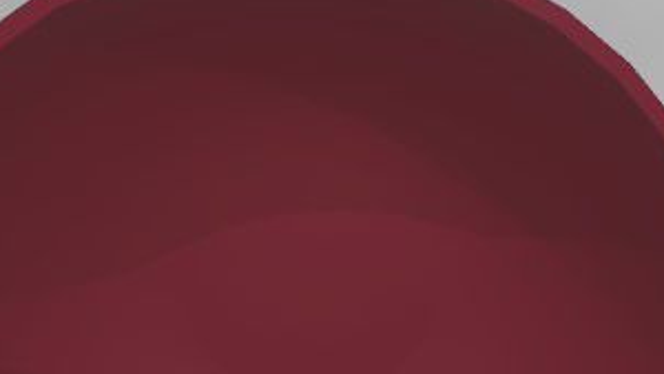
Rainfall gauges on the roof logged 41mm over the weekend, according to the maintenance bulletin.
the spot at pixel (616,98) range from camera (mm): 122
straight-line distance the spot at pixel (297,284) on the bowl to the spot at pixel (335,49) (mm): 59
